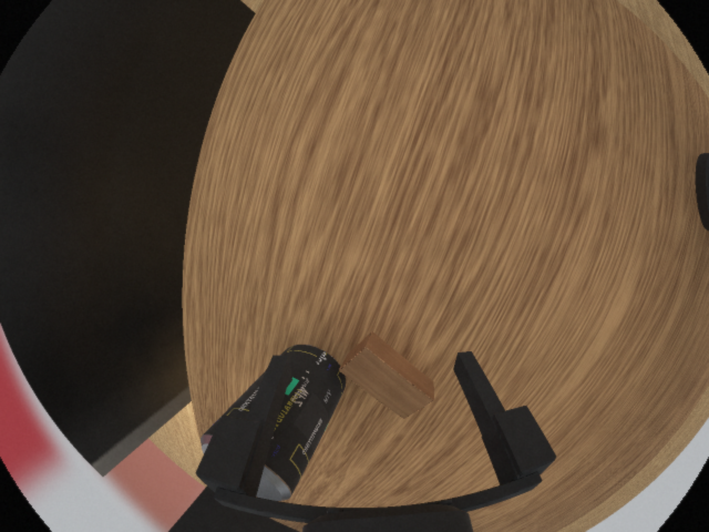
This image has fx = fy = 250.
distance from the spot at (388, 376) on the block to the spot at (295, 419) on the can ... 2.9 inches
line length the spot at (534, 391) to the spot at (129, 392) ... 32.3 inches
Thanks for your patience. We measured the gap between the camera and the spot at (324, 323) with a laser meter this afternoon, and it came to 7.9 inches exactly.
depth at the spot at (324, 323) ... 7.9 inches
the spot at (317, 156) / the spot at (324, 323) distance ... 5.1 inches
